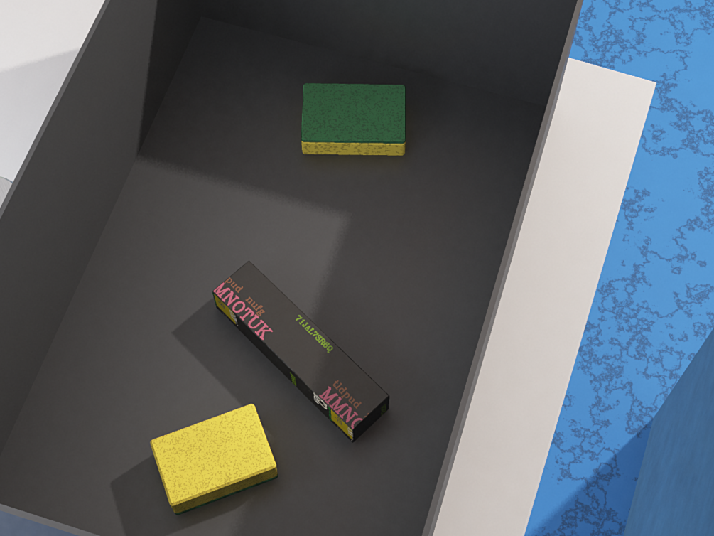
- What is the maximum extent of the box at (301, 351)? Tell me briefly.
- Maybe 19.3 centimeters.
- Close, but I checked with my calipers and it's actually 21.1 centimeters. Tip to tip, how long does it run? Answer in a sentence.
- It's 21.1 centimeters long.
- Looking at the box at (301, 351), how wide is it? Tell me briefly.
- 5.8 centimeters
